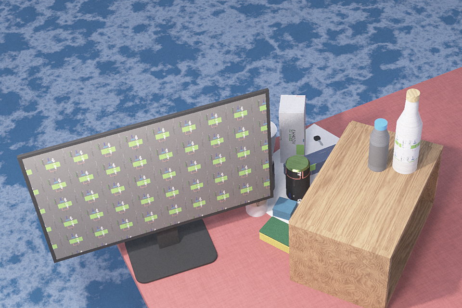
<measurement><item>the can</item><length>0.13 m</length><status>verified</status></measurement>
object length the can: 0.13 m
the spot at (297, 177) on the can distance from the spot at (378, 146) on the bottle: 0.29 m
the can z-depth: 2.03 m
